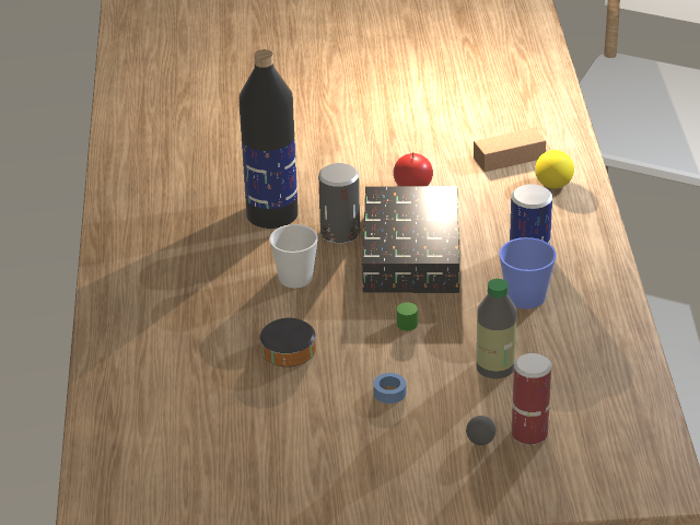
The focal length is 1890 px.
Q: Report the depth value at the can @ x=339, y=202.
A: about 3.08m
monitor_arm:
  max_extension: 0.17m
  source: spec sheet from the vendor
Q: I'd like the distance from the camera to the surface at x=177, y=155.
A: about 3.36m
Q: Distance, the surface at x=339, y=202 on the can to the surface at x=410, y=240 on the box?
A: about 0.14m
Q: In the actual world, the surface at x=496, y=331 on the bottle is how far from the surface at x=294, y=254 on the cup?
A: about 0.38m
